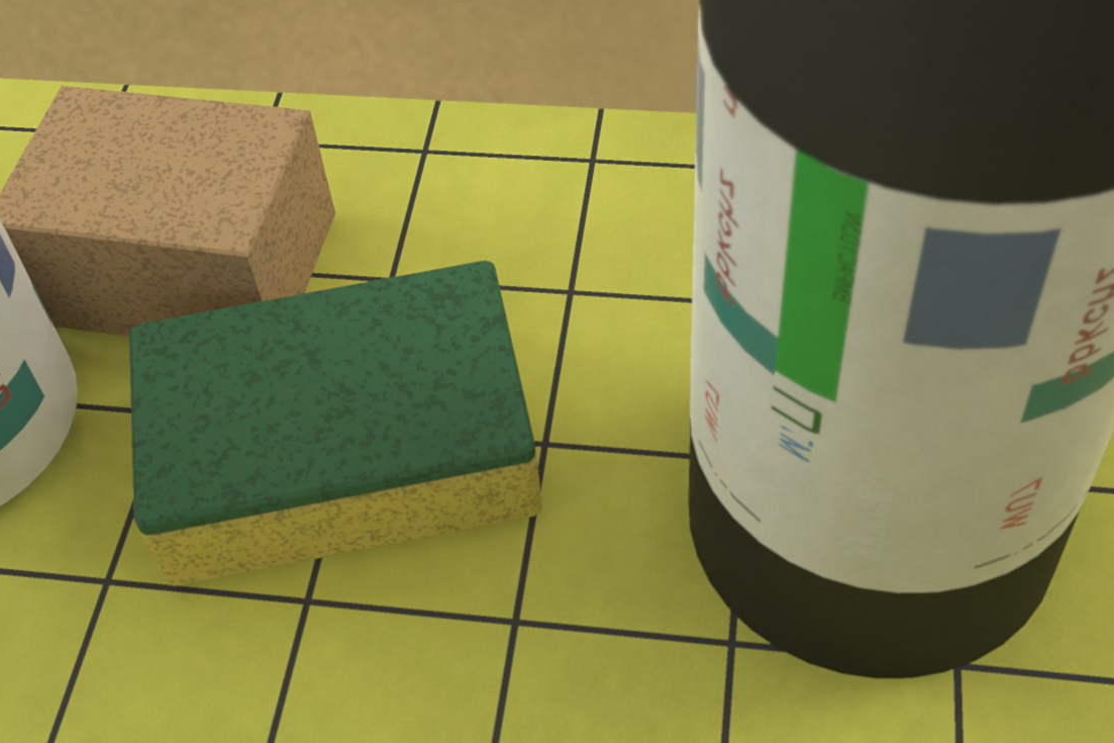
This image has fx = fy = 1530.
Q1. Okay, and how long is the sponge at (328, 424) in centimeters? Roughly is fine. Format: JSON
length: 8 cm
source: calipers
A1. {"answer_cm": 8}

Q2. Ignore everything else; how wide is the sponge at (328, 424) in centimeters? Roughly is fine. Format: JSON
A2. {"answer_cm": 6}

